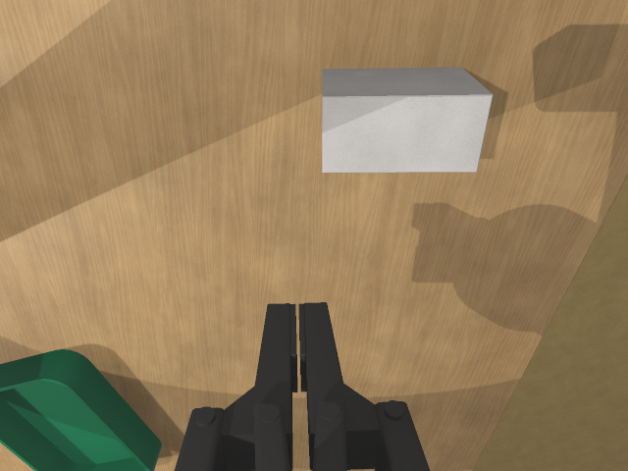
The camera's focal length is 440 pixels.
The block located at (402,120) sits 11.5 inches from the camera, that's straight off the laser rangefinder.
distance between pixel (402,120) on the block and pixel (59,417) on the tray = 23.7 inches
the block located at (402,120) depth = 11.5 inches
